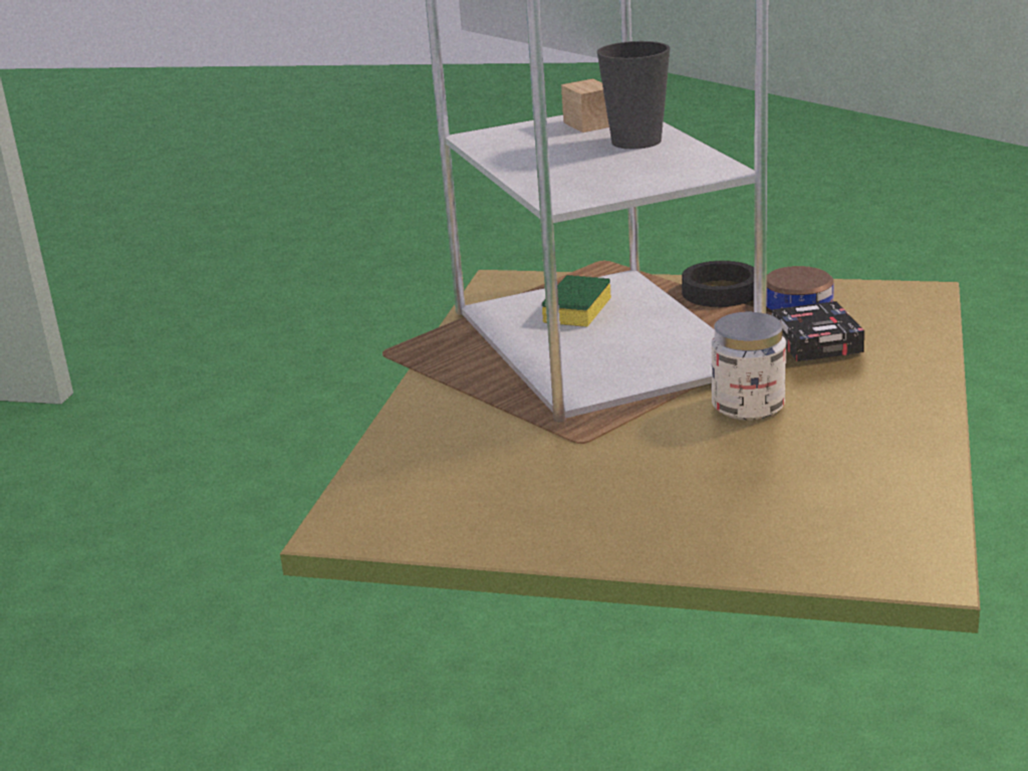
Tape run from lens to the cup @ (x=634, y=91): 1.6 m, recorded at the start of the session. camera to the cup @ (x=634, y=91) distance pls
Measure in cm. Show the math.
Depth ~ 160.0 cm (from the question)
So the depth is 160.0 cm.
